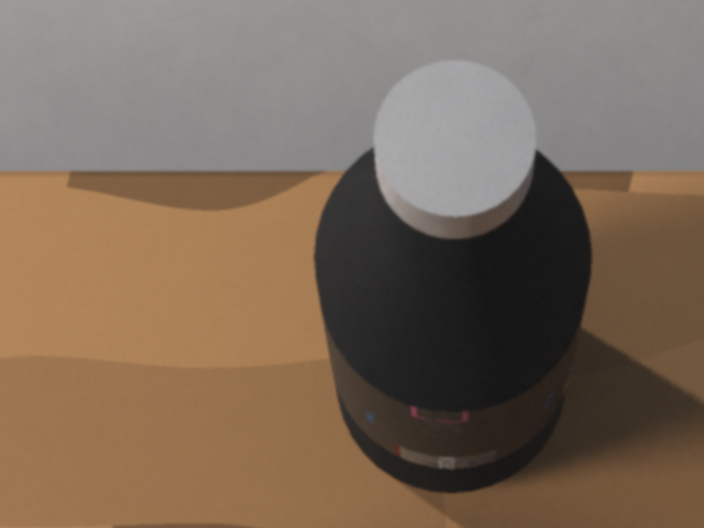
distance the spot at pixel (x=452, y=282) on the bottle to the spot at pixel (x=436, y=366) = 3.5 cm.
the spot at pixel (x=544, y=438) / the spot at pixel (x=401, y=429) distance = 7.3 cm.
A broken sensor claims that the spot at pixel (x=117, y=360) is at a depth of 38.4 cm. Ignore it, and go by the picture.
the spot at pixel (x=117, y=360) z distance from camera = 76.8 cm.
